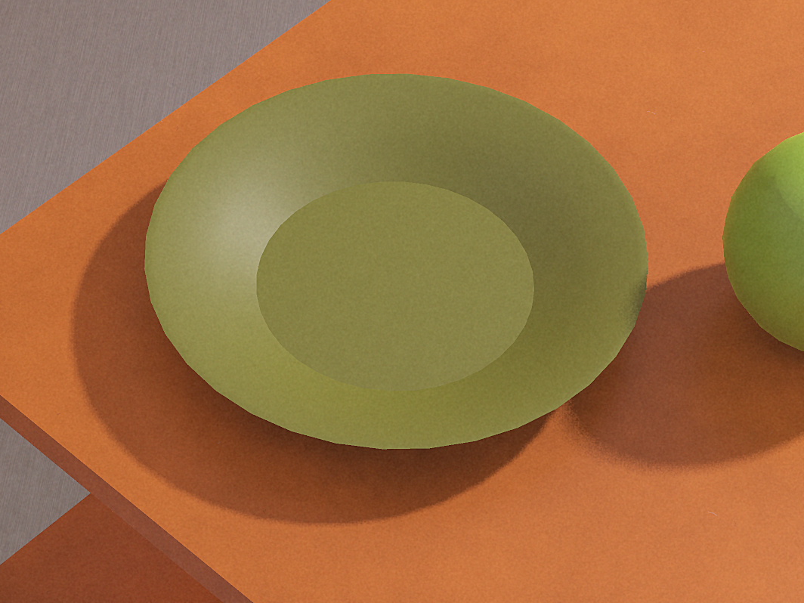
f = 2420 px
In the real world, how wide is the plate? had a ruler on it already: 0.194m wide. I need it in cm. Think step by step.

Physical span ≈ 19.4 cm (from the question)
Answer: 19.4 cm
